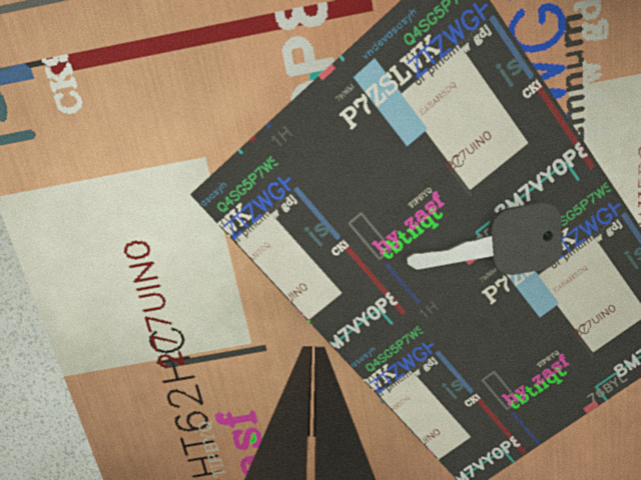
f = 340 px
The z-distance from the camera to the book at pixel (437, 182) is 5in.
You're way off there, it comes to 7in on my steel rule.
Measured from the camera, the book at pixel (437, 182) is 7in away.
